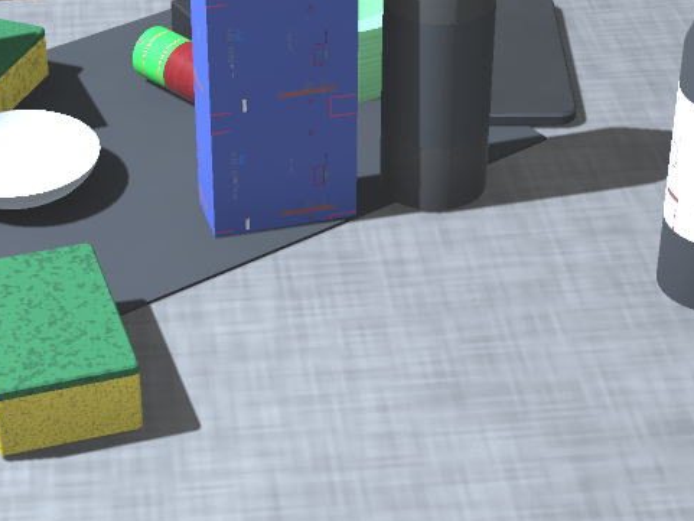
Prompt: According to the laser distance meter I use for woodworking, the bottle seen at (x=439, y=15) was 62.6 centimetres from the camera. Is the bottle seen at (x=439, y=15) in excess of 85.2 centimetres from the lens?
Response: nope

